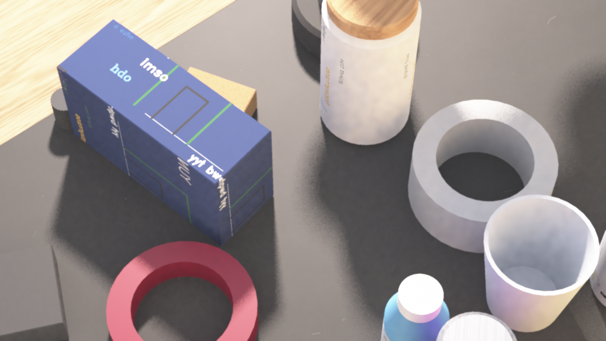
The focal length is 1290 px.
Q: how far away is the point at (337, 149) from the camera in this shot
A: ~106 centimeters
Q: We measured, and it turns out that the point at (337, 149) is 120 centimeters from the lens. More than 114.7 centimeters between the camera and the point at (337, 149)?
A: Yes
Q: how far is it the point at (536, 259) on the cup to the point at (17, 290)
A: ~44.3 centimeters
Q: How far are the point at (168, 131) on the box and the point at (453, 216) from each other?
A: ~25.2 centimeters
